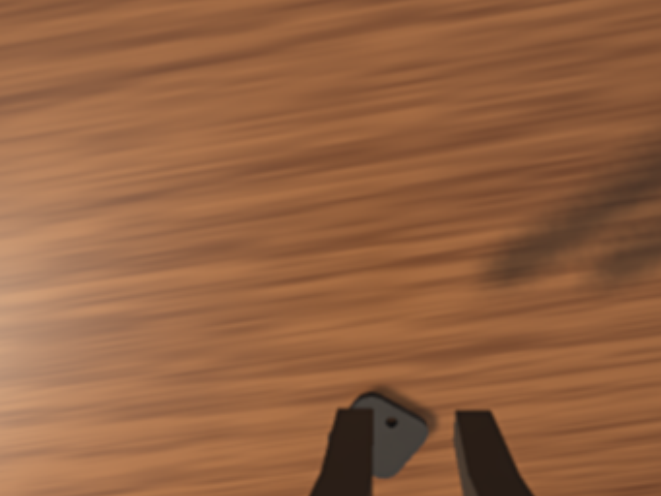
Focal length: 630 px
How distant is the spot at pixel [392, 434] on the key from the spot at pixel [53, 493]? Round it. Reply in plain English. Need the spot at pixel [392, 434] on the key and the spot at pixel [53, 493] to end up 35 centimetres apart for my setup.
About 11 centimetres, straight-line.

